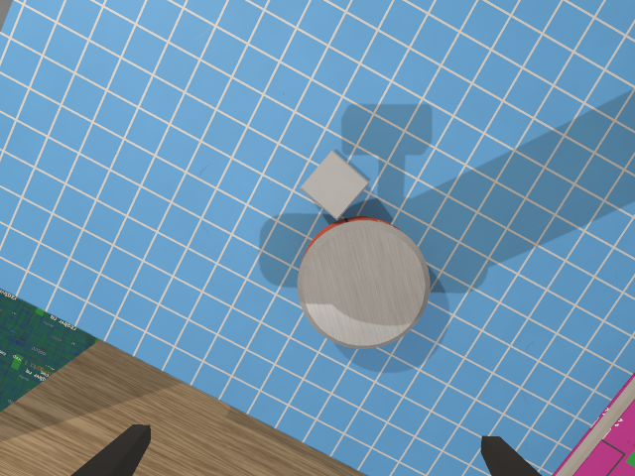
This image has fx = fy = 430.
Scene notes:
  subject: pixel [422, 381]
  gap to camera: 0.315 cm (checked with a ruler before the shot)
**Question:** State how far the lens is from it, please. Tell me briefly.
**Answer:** 0.315 cm can't be right. It looks like about 0.315 m.

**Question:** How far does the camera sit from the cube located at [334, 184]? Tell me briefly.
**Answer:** Its depth is about 0.265 m.

